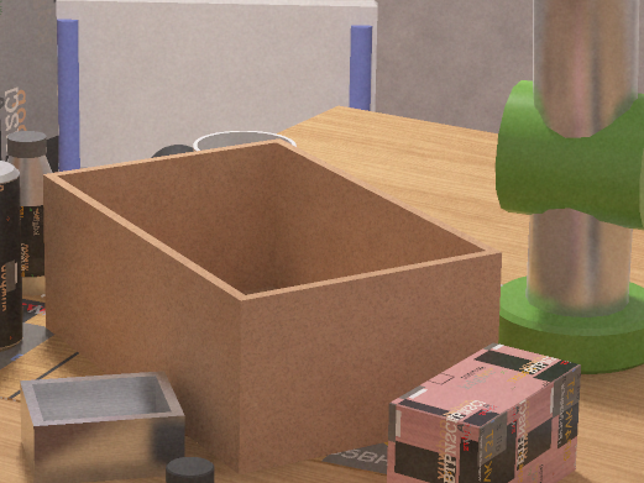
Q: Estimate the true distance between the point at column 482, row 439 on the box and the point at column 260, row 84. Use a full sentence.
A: The vector from the point at column 482, row 439 on the box to the point at column 260, row 84 has a length of 174 centimeters.
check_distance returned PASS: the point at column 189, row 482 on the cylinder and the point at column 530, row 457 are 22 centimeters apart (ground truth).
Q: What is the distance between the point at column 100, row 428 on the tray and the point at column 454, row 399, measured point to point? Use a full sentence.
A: As the crow flies, the point at column 100, row 428 on the tray to the point at column 454, row 399 is 23 centimeters.
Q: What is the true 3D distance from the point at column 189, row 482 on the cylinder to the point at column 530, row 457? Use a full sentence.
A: Measured in 3D, the distance from the point at column 189, row 482 on the cylinder to the point at column 530, row 457 is 22 centimeters.
